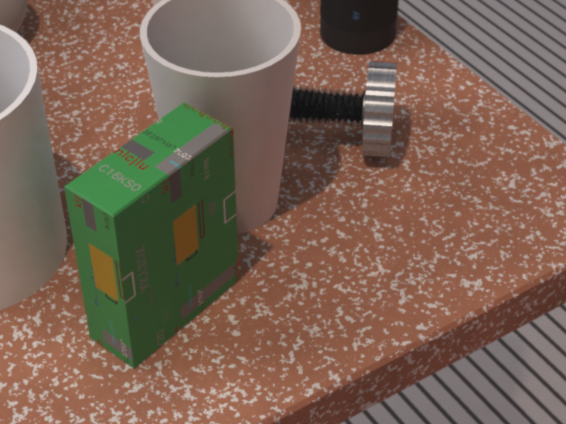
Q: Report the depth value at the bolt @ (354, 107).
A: Roughly 0.617 metres
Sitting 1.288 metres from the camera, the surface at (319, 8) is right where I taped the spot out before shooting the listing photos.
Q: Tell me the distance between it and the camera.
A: 1.288 metres
